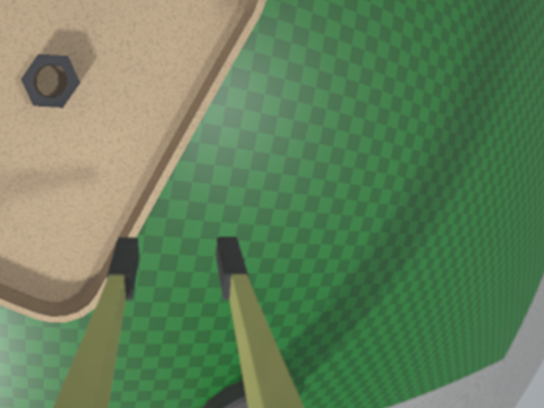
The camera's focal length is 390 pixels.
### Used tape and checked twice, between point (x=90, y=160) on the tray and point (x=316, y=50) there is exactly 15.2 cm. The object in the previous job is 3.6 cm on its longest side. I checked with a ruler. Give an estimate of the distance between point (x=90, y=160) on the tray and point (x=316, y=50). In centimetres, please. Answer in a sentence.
The straight-line distance between point (x=90, y=160) on the tray and point (x=316, y=50) is 15.2 cm.

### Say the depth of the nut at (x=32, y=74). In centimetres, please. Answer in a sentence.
Seen from the camera, the nut at (x=32, y=74) lies at a depth of 14.7 cm.

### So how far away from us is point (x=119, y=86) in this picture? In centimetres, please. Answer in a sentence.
In camera coordinates, point (x=119, y=86) has a depth of 18.1 cm.

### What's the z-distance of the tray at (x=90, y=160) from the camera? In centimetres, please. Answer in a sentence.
In camera coordinates, the tray at (x=90, y=160) has a depth of 18.6 cm.

